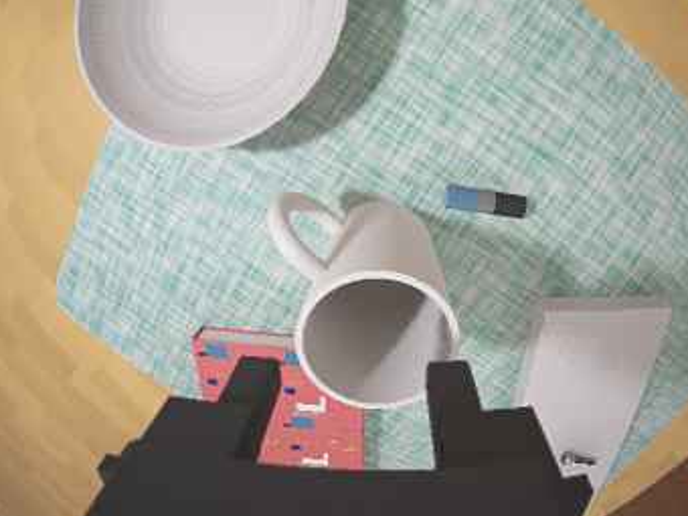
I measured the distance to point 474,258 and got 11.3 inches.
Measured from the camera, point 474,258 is 11.3 inches away.
